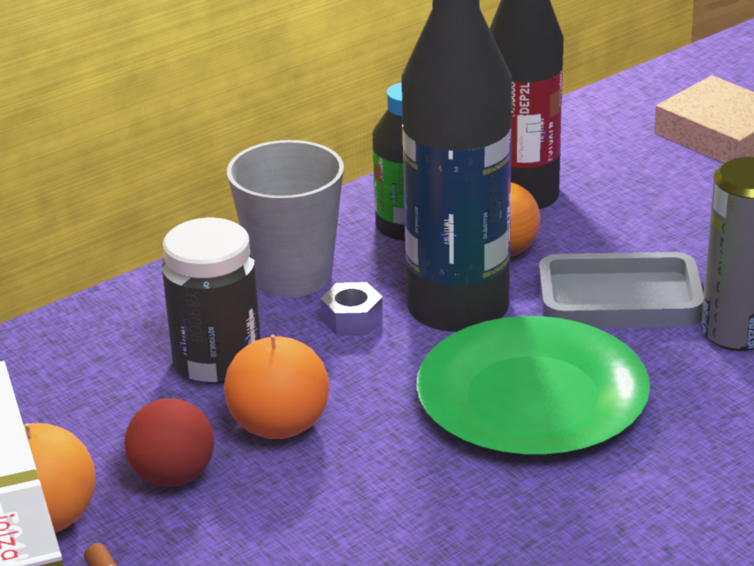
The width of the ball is 2.2 inches.
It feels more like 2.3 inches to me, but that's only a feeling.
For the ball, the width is 2.2 inches.
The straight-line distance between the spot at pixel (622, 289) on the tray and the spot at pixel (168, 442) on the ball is 15.3 inches.
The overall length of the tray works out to 4.7 inches.
